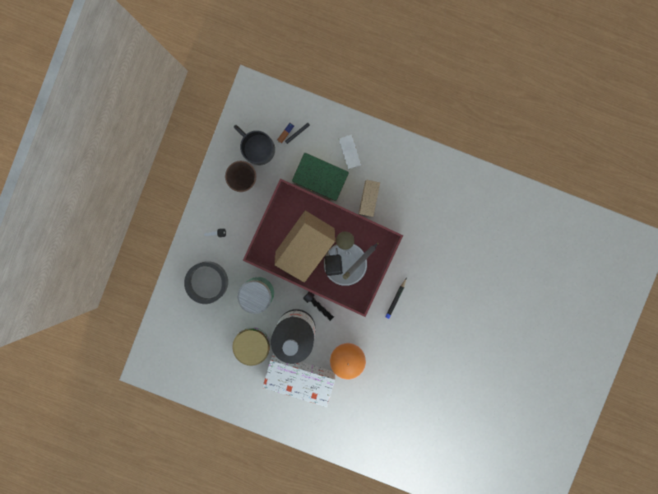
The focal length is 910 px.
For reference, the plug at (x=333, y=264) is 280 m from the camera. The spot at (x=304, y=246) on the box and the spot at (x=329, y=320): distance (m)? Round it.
I'd say 0.2 m.

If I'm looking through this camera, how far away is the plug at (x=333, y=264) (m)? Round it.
About 2 m, going by the photo. Is 280 m a typo?

